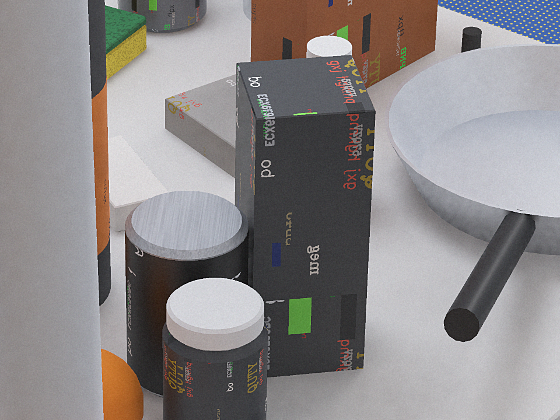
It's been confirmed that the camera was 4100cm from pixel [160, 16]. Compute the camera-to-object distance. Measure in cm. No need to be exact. I think there's been a mix-up: it looks like 183cm, not 4100cm.
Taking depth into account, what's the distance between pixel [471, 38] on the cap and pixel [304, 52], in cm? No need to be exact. About 17cm.
